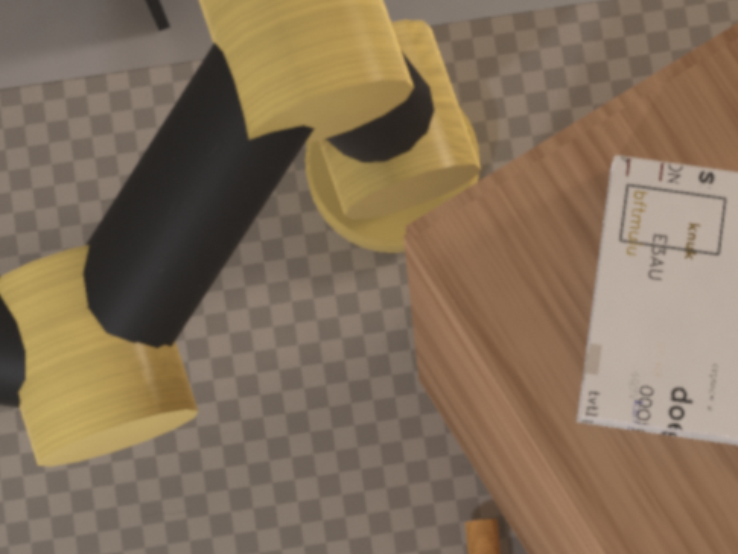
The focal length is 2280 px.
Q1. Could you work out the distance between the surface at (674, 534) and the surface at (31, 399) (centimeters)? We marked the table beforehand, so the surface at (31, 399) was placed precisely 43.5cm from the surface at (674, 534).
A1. 43.5

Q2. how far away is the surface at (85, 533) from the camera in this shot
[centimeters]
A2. 177.7

